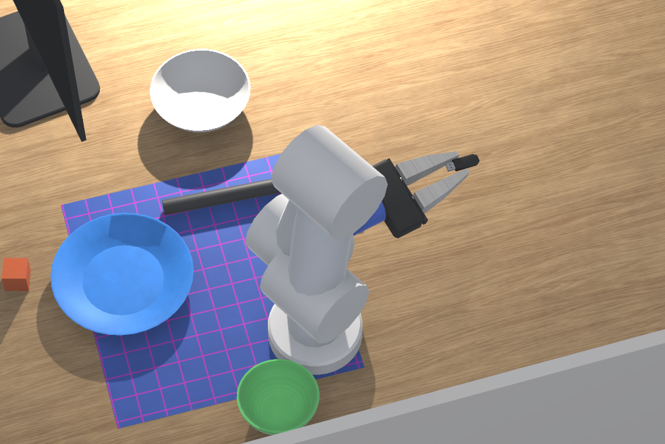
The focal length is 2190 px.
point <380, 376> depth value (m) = 3.31
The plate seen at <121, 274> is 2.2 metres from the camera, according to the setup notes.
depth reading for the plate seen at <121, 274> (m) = 2.2
